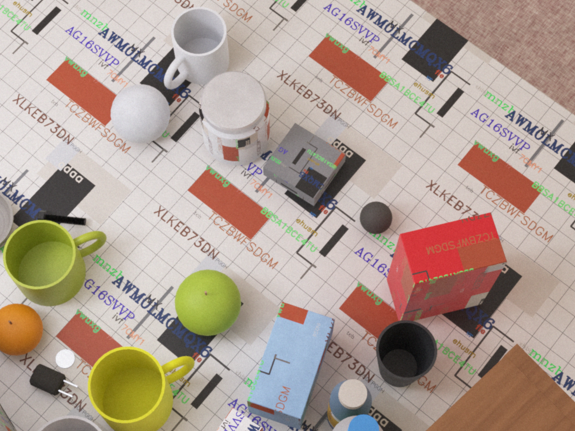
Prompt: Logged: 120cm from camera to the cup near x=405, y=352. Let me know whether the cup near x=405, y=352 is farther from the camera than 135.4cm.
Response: Nope

